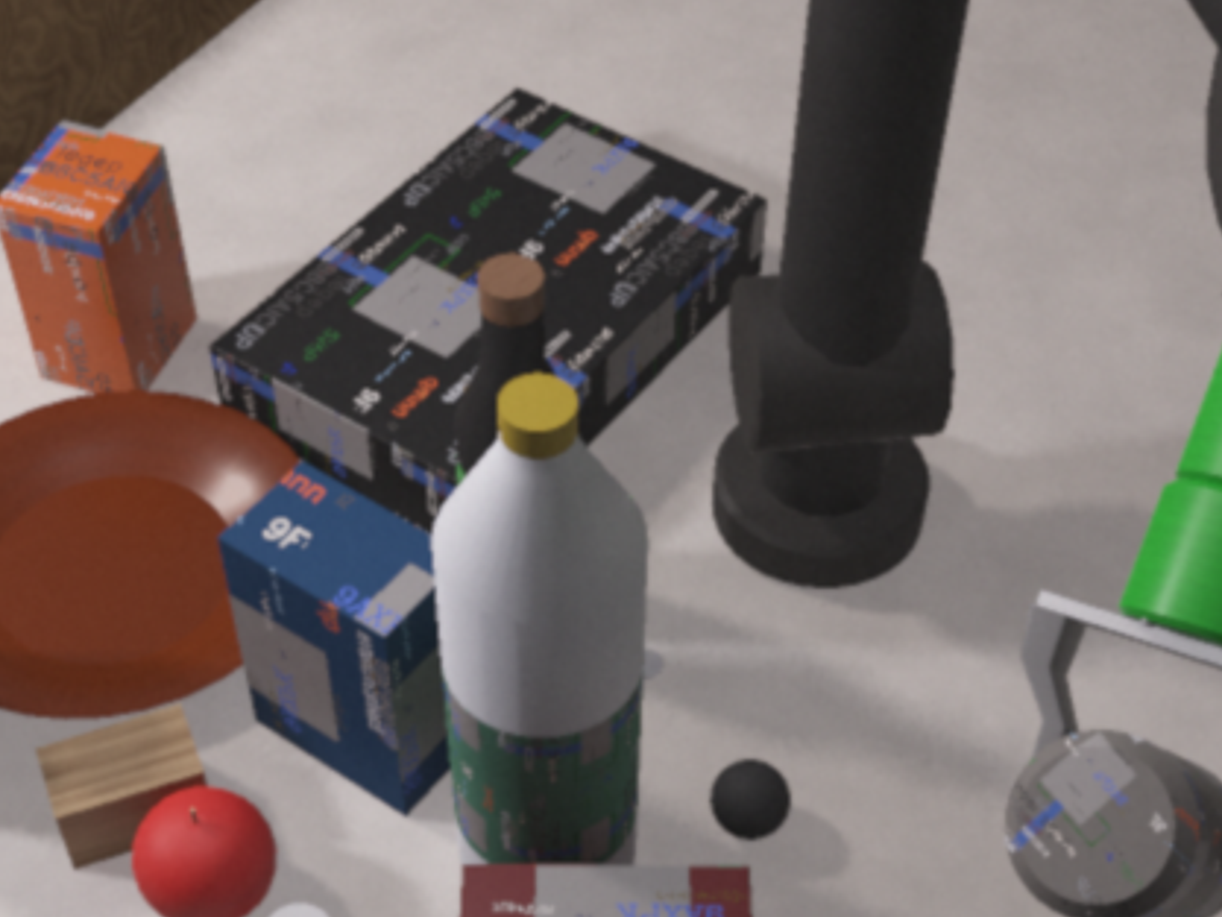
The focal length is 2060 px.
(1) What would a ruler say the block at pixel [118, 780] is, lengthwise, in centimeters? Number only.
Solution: 7.3
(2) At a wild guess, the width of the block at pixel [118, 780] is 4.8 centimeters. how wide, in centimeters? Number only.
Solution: 5
